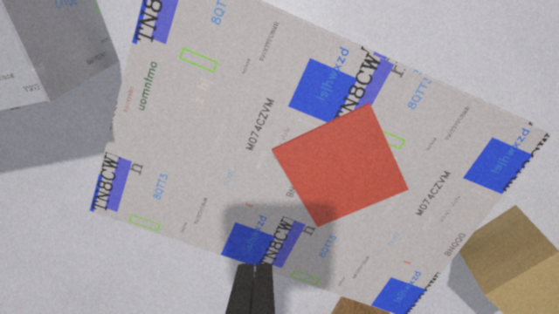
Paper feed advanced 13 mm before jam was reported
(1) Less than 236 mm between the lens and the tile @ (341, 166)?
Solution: yes
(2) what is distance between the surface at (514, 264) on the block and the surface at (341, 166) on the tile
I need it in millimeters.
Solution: Roughly 100 mm in a straight line.
